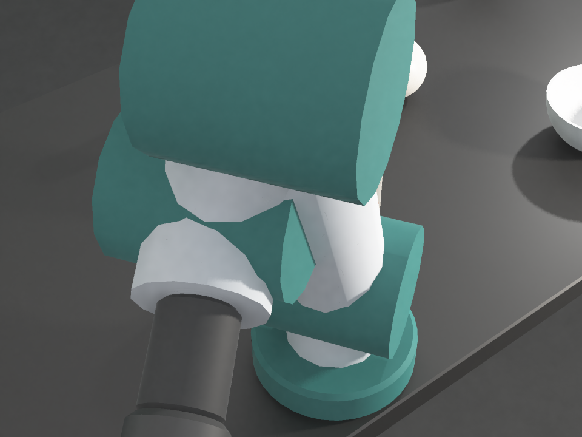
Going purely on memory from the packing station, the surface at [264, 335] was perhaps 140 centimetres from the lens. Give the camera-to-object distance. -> About 77.5 centimetres.
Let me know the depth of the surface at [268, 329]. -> It's roughly 78 centimetres from the lens.
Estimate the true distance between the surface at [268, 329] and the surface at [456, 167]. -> It comes to 30.4 centimetres.
